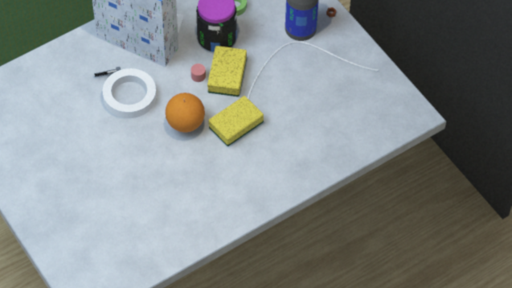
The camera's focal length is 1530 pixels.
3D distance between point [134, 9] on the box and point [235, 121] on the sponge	0.31 m
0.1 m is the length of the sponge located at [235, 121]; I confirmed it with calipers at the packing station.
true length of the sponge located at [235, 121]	0.1 m
